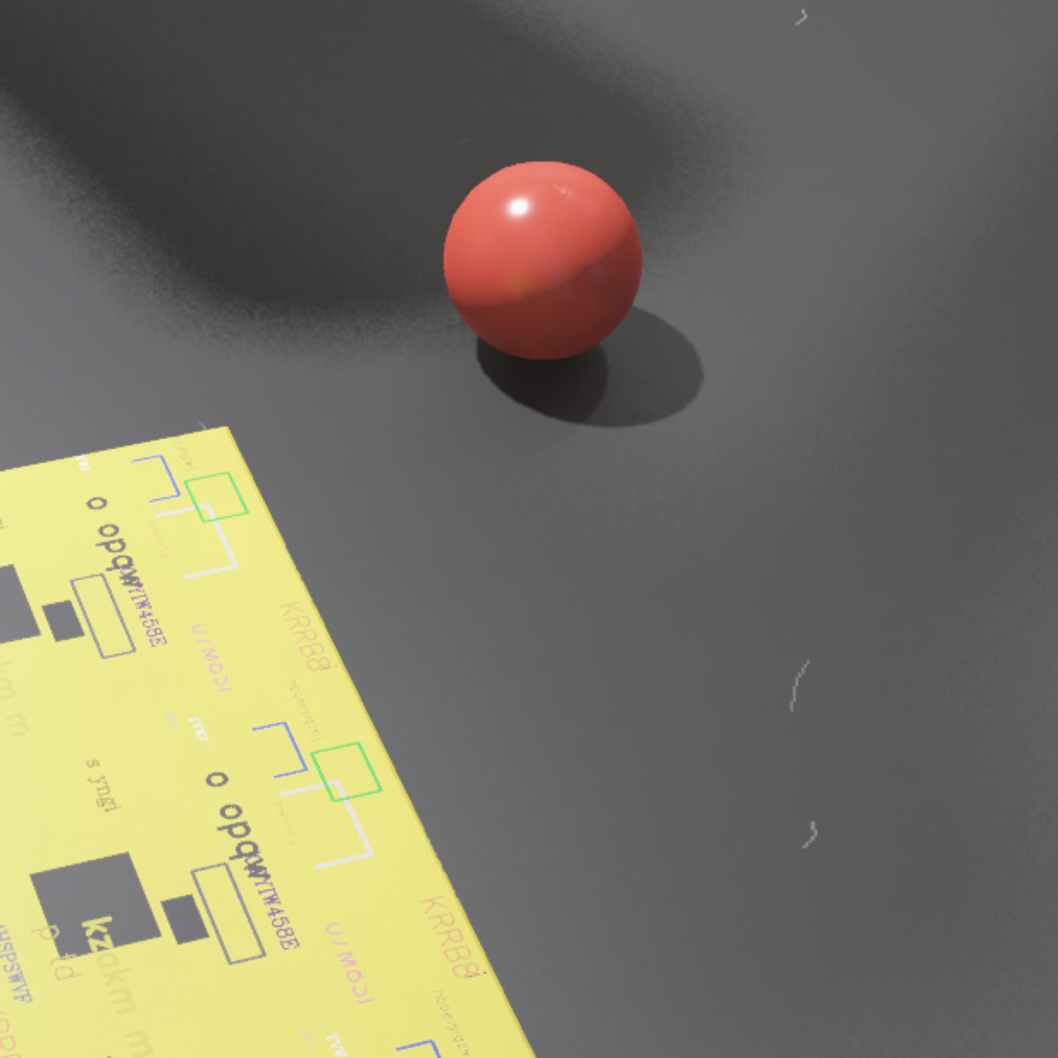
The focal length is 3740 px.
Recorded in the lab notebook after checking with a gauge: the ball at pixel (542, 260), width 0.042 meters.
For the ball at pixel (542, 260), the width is 0.042 meters.
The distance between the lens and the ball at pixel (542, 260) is 0.784 meters.
